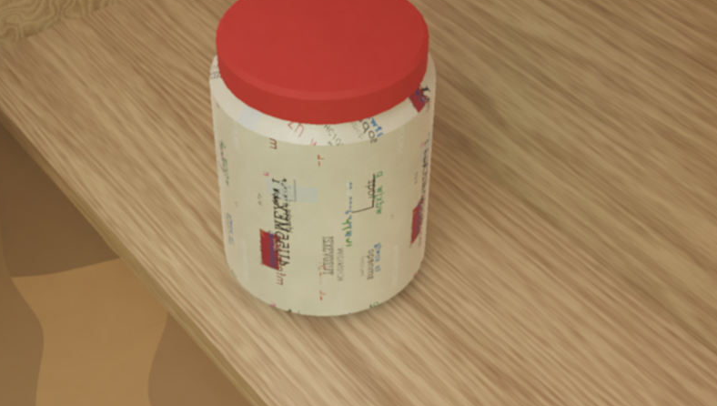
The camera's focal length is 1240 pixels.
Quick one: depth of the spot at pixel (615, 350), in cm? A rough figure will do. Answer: I'd estimate 50 cm.
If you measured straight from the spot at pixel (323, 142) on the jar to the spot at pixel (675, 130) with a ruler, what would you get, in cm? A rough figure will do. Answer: 13 cm
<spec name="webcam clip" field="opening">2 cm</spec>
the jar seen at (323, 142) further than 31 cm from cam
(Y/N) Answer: Y
